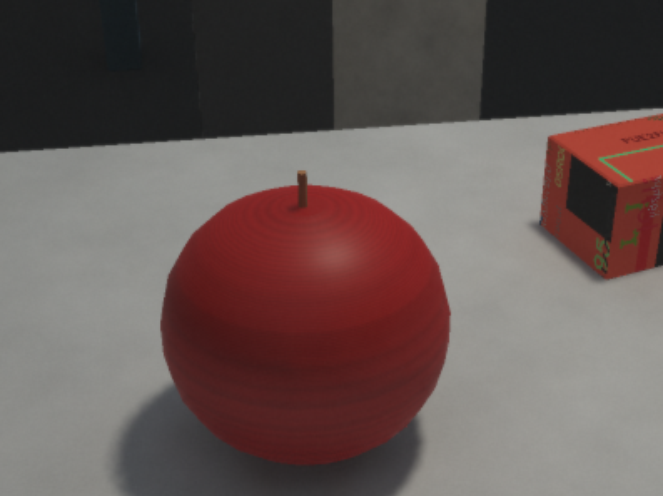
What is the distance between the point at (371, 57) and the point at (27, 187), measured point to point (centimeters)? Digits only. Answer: 156.8
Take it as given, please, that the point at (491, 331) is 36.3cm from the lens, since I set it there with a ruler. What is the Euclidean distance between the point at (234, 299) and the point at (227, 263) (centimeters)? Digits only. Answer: 1
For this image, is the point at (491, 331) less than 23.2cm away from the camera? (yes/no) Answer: No
